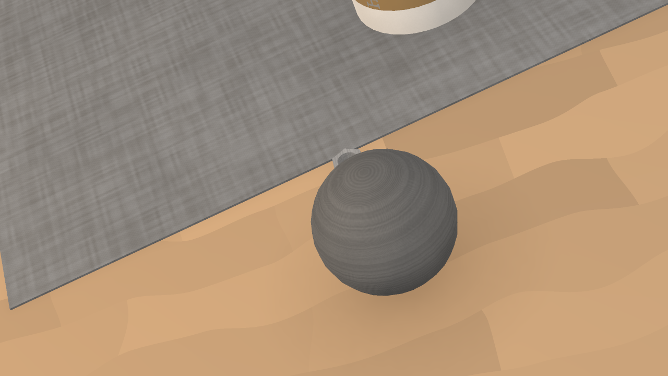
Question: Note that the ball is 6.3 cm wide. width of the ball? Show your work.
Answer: True size ≈ 6.3 cm (as stated)
No estimate is needed, so the answer is 6.3 cm.
